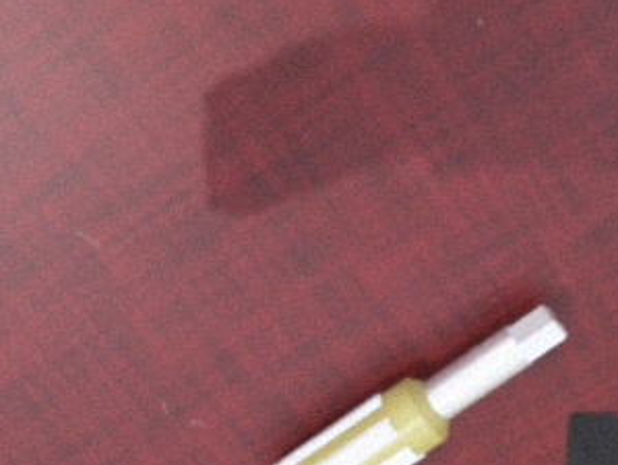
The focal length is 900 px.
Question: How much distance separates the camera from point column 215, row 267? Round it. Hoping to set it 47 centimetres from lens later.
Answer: About 21 centimetres

